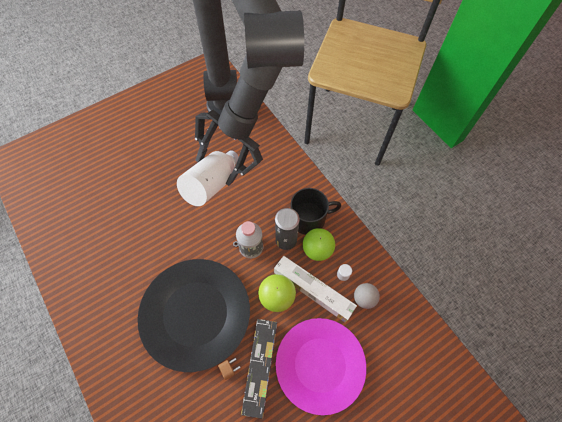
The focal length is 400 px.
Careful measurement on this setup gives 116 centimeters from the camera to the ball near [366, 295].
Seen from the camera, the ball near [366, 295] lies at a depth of 116 centimeters.
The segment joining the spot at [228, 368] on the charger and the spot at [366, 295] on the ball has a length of 44 centimeters.
